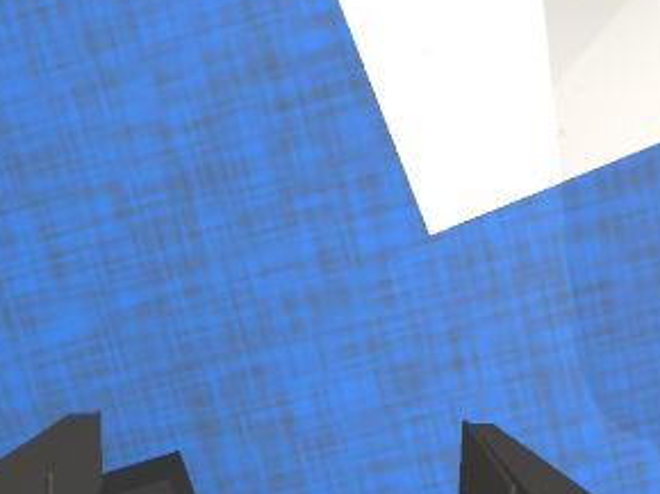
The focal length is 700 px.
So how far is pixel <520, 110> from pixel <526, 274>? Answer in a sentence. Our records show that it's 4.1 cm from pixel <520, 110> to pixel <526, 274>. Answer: That's given as 4.1 cm.
